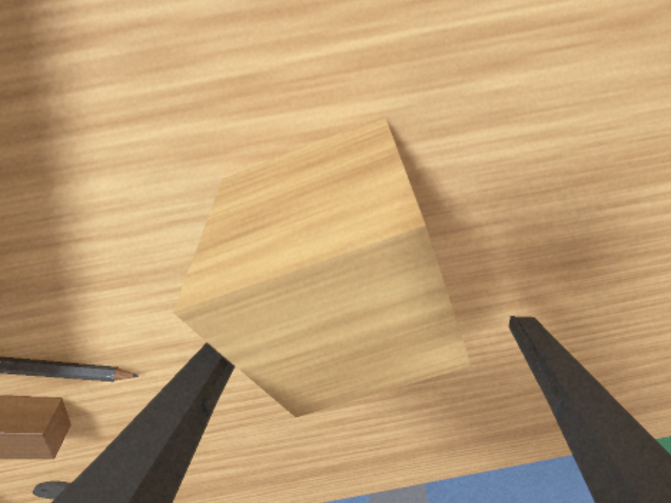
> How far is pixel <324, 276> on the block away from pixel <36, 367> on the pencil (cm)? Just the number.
18.1
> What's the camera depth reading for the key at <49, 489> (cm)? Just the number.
29.2
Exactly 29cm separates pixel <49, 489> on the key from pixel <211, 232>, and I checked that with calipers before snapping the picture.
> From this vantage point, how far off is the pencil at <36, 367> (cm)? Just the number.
18.6
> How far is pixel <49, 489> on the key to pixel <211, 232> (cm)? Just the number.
29
